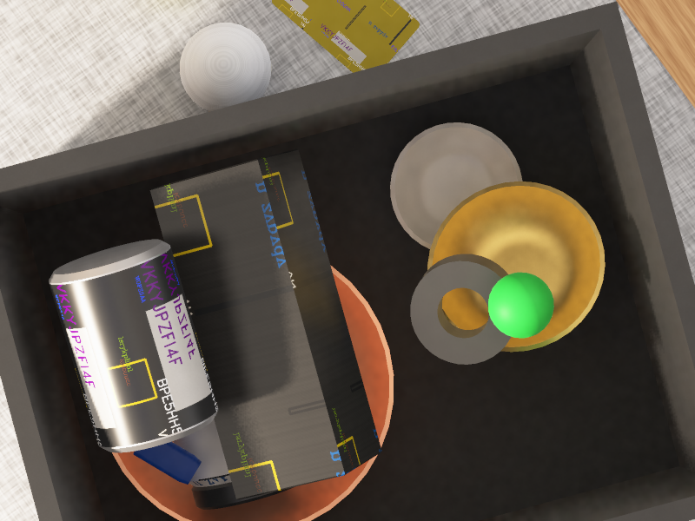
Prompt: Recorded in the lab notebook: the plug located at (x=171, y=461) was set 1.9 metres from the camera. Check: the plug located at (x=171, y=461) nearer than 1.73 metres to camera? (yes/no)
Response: no

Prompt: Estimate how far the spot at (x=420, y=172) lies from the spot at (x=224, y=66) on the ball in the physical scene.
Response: approx. 0.17 metres

